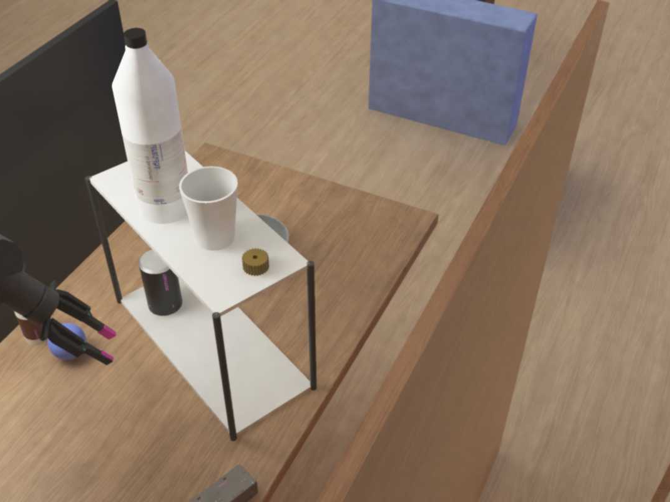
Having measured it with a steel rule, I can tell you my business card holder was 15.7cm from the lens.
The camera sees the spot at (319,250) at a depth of 171.6cm.
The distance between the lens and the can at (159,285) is 150.8cm.
